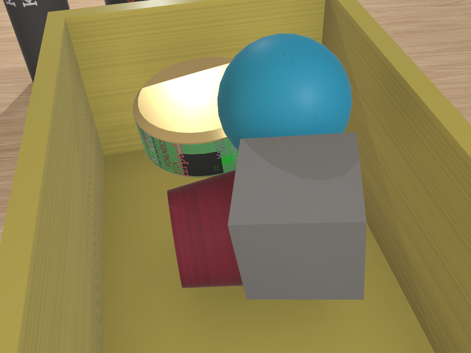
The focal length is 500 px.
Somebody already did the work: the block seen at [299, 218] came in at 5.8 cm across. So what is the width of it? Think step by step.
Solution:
Physical span ≈ 5.8 cm (your figure)
There's nothing to calculate: the width is 5.8 cm.
